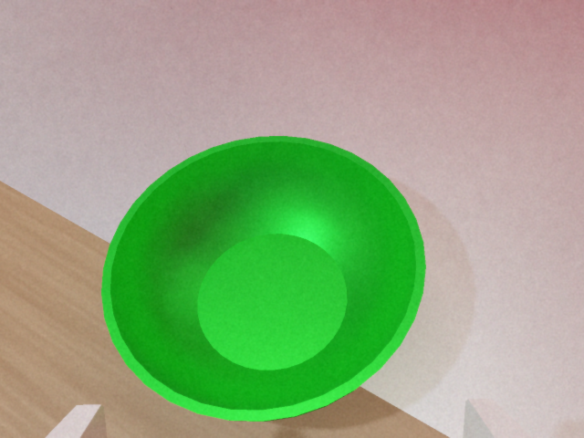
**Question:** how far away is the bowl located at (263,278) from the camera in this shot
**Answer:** 0.216 m

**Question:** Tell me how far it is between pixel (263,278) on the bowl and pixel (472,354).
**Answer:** 0.08 m

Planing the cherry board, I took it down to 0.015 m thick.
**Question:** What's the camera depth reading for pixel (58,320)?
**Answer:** 0.219 m

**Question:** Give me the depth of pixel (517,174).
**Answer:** 0.238 m

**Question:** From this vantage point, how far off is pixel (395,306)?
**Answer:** 0.187 m

